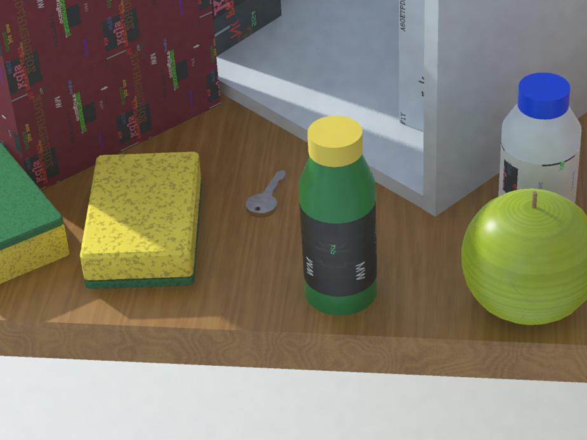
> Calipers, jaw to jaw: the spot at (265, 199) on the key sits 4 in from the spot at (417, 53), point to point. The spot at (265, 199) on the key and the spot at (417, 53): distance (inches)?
That's given as 4 in.
